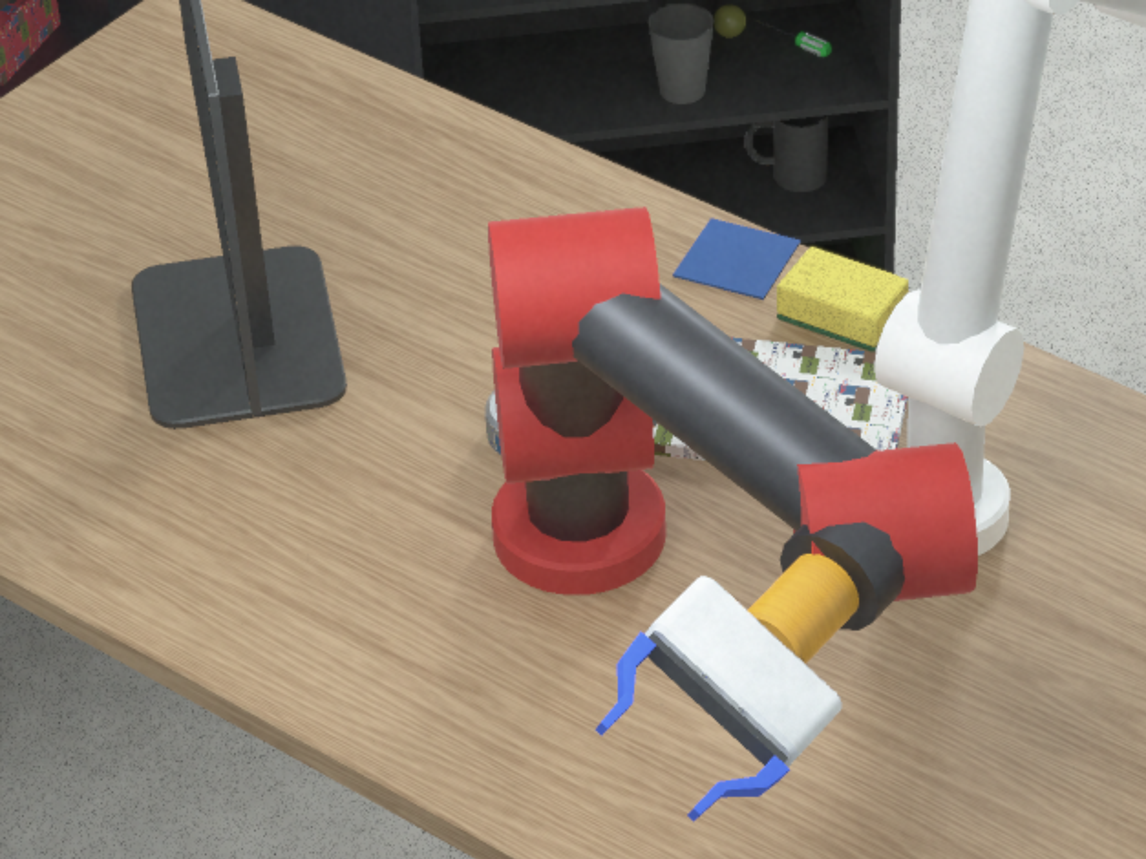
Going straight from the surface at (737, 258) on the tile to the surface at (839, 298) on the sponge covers 0.14 m.
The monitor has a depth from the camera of 3.12 m.
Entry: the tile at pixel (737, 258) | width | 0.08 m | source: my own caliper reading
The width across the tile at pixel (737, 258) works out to 0.08 m.
